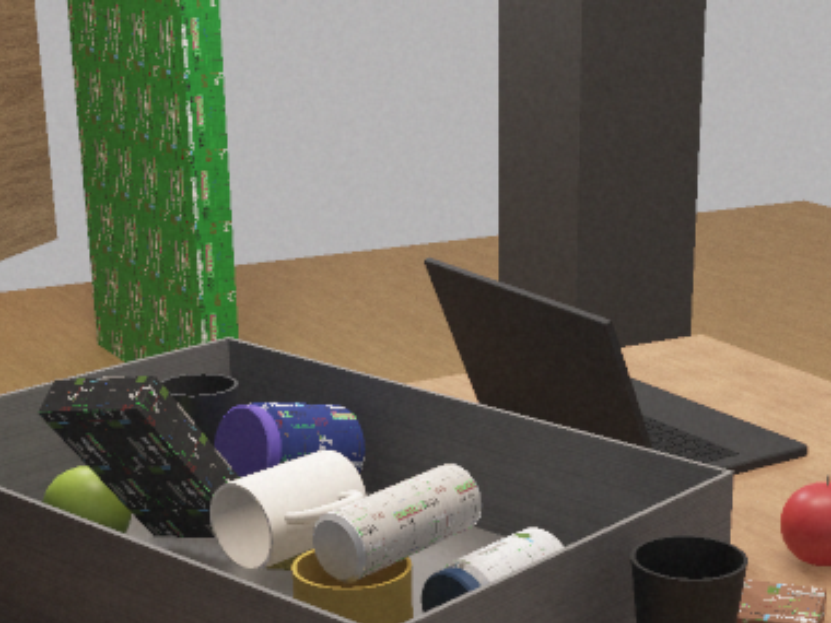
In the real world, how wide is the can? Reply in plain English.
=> The can has a width of 0.05 meters.
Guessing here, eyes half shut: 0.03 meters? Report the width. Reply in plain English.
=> Width-wise, the can comes in at 0.05 meters.
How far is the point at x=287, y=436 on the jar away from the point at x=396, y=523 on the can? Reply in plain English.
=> Measured in 3D, the distance from the point at x=287, y=436 on the jar to the point at x=396, y=523 on the can is 0.28 meters.
